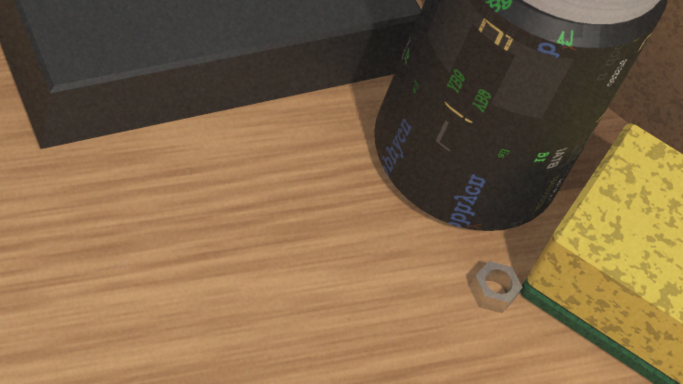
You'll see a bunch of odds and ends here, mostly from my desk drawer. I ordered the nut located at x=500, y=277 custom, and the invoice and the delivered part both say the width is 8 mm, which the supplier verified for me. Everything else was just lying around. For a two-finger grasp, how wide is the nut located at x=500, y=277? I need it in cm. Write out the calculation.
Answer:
True size = 0.8 cm (your figure)
There's nothing to calculate: the width is 0.8 cm.
